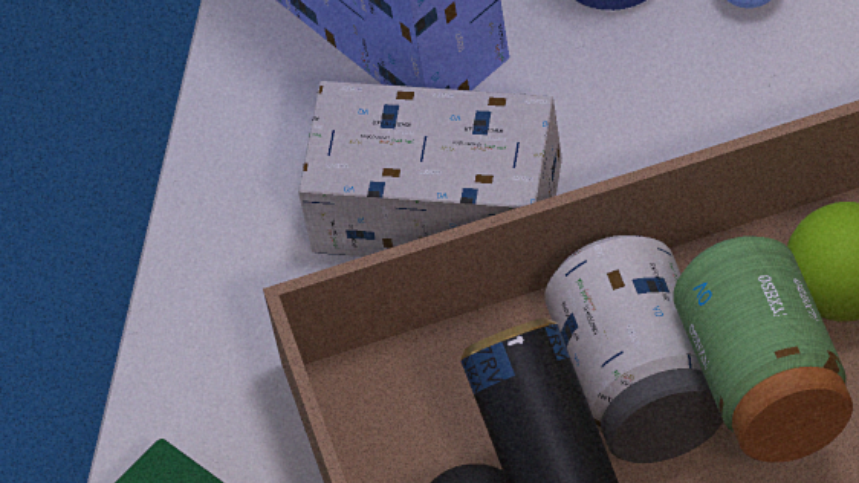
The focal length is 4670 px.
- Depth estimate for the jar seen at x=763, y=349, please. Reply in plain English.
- It's 7.8 ft away.
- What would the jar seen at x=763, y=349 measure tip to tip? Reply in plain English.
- Approximately 0.4 ft.
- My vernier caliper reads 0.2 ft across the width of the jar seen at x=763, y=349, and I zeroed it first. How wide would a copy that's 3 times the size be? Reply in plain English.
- It works out to 0.6 ft.
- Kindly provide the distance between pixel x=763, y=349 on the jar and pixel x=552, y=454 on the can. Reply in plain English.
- I get 0.4 ft.
